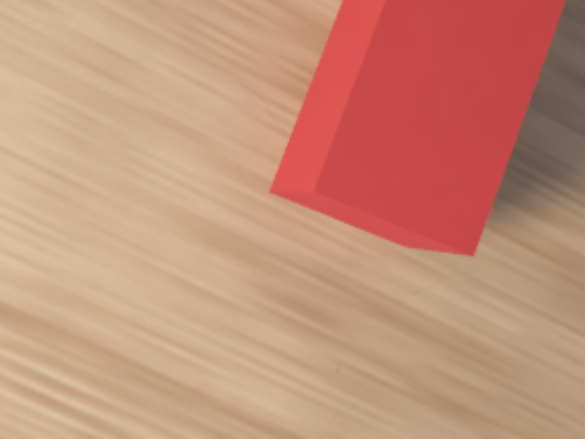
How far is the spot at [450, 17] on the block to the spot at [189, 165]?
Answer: 9.1 cm.
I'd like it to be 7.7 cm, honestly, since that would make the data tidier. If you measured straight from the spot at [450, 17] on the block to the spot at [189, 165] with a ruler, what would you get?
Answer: 9.1 cm.
